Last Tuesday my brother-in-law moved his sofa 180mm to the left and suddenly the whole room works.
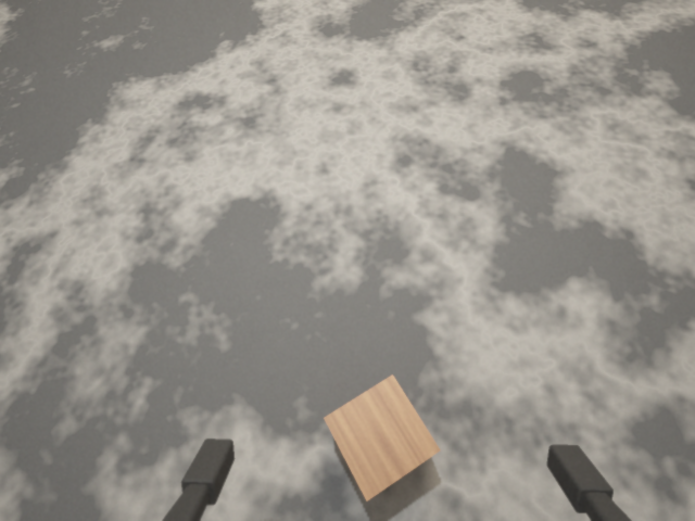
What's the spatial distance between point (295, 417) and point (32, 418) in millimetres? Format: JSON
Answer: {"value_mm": 148}
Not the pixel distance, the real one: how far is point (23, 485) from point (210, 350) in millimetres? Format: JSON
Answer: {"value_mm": 111}
